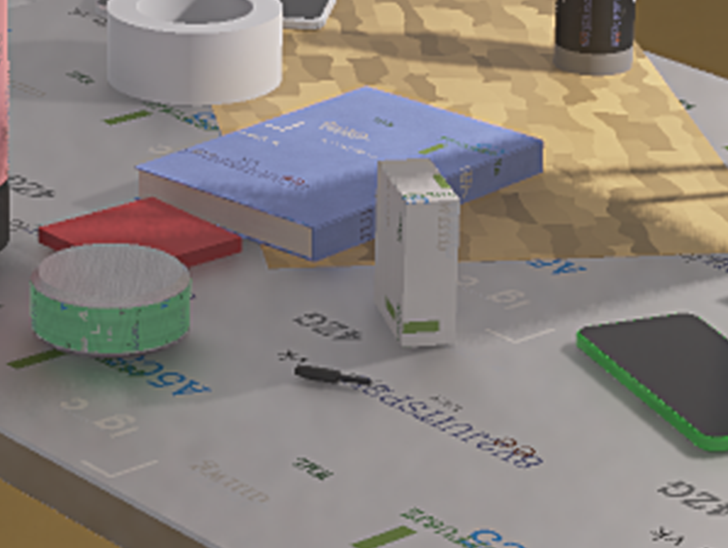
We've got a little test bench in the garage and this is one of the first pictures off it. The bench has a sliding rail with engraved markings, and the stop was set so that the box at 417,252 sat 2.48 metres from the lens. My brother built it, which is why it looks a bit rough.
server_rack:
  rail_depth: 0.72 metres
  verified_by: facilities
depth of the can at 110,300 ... 2.46 metres
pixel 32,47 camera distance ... 3.12 metres
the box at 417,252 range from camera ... 2.48 metres
